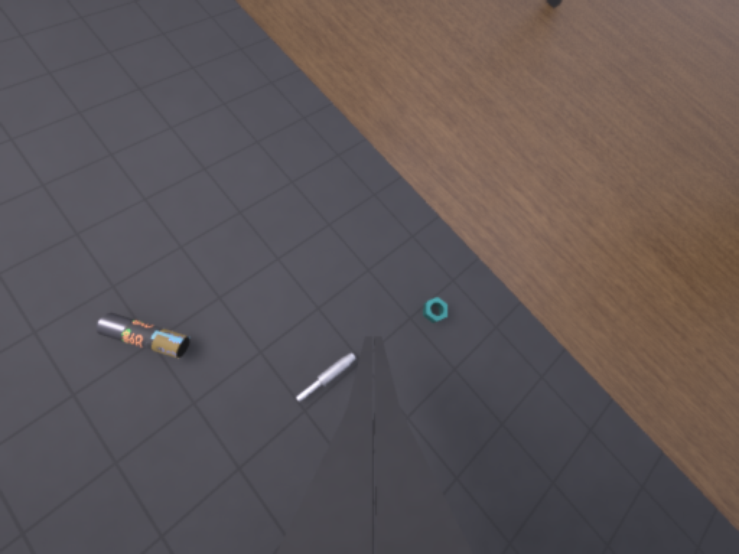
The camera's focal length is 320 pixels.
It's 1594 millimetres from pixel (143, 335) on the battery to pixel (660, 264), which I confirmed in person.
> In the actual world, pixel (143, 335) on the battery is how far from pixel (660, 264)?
1594 millimetres
